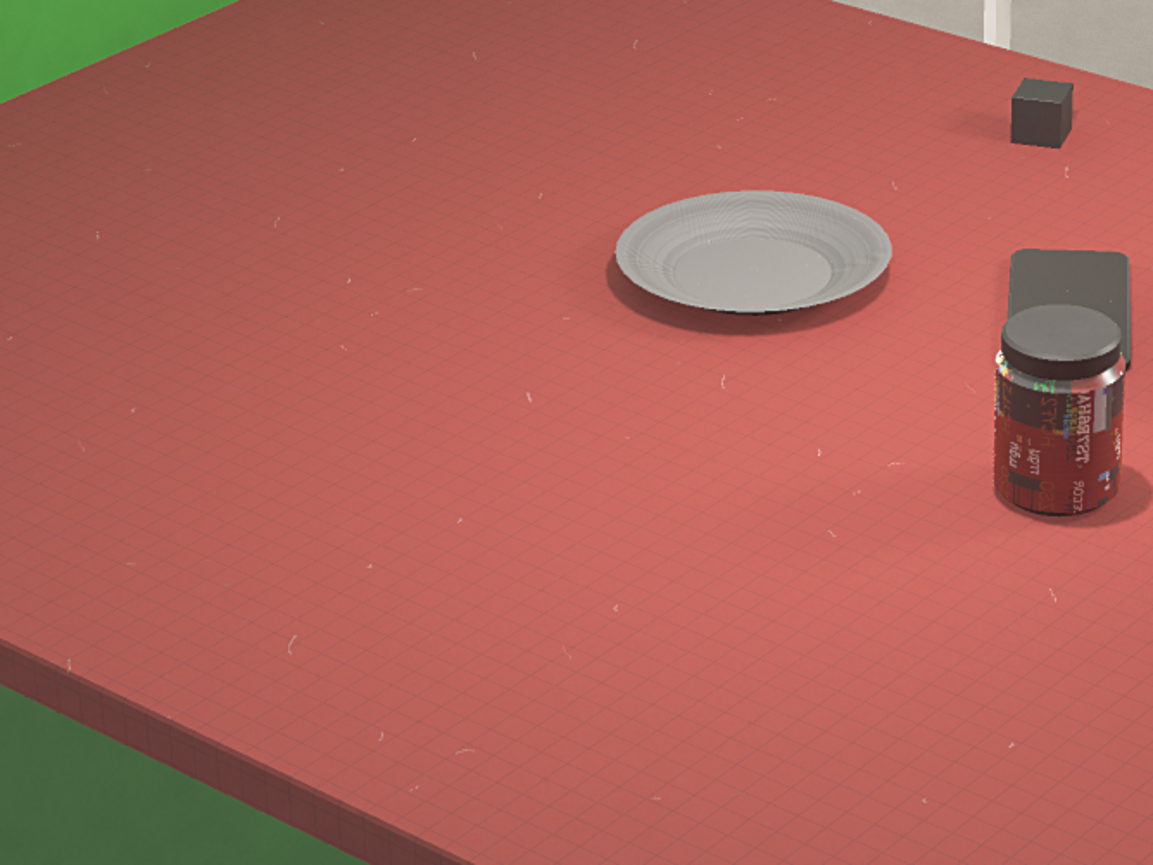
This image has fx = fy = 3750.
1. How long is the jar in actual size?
Looks like 0.11 m.
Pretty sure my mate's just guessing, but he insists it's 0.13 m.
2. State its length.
Probably 0.11 m.
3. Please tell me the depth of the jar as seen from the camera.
Close to 2 m.
